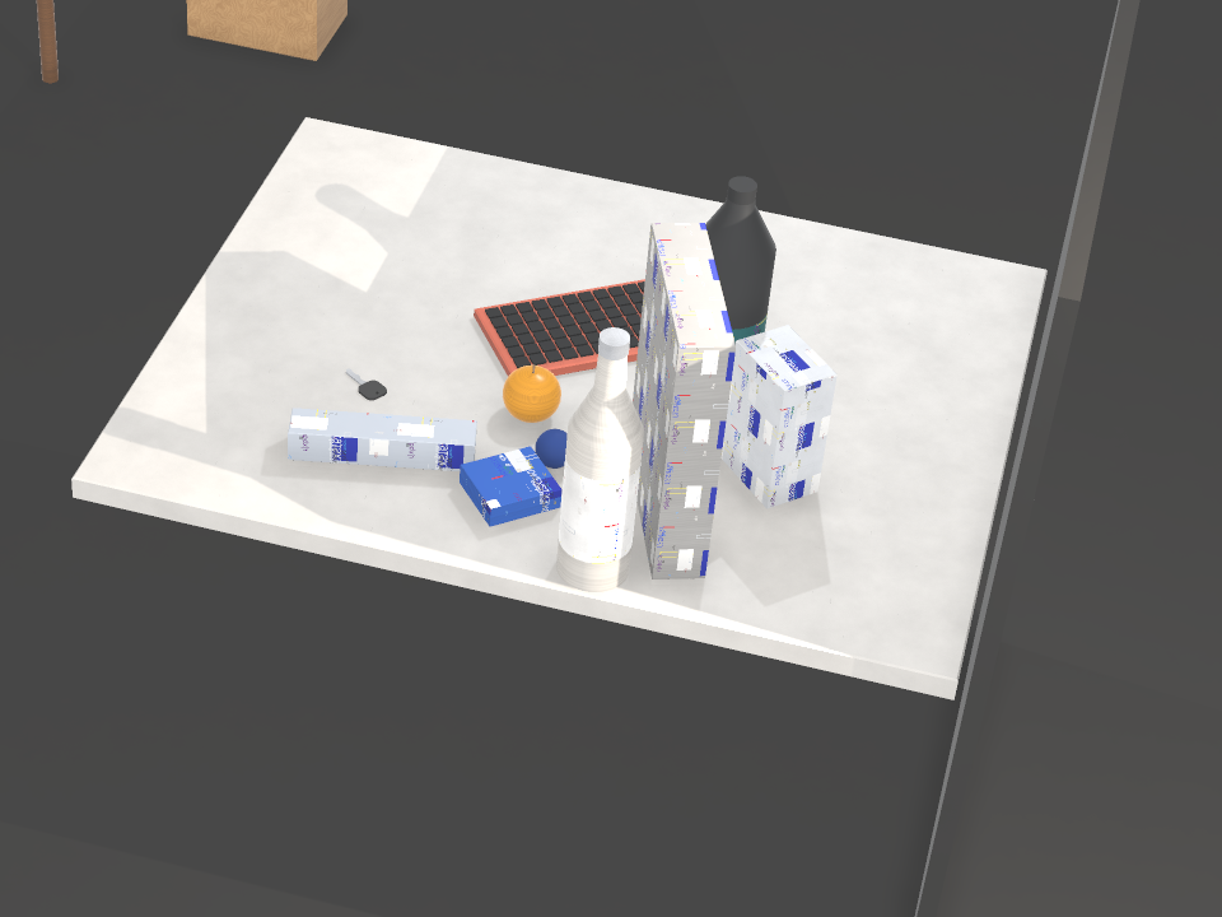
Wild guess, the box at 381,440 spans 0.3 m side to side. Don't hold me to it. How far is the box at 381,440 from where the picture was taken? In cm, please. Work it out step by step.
Actual size ≈ 5.6 cm
Edges: (380, 466), (383, 413)
Size in the image = √((383 - 380)² + (466 - 413)²) = 53 px
Focal length ≈ 2660 px
Depth = focal length · actual size / size in the image = 2660 · 5.6 / 53 = 281.1 cm
